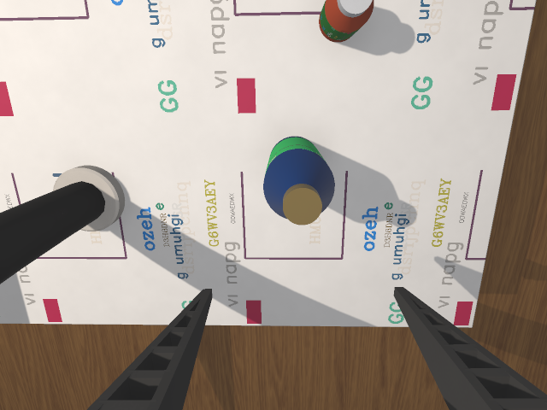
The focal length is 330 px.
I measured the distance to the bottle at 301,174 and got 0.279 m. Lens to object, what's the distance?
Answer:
0.279 m
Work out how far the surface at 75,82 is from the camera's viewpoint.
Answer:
Approximately 0.422 m
